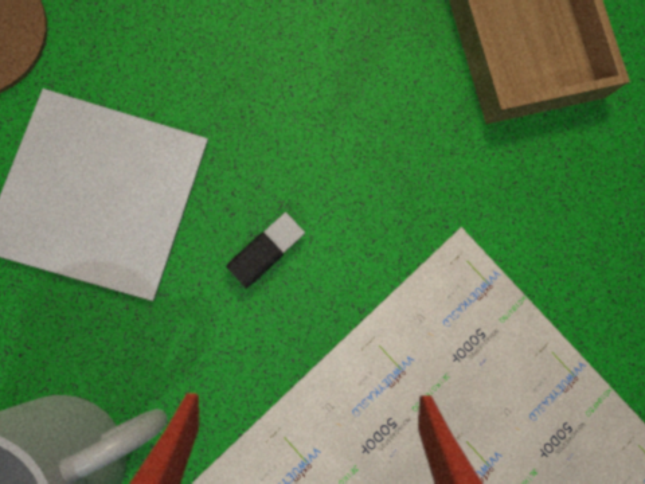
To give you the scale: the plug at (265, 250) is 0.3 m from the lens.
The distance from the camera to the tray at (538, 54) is 0.342 m.
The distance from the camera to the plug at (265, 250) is 0.3 m.
